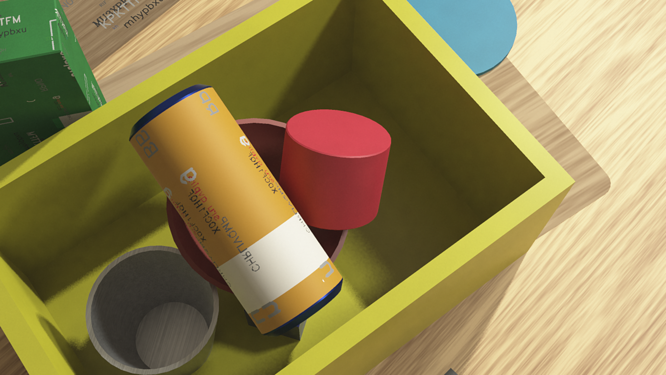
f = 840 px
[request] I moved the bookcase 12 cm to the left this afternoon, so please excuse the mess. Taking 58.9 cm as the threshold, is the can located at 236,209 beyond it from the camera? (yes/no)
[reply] No
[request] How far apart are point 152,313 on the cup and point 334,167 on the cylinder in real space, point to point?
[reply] About 18.9 cm
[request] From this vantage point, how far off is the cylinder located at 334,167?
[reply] About 44.7 cm
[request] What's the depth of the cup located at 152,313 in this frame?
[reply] About 55.8 cm
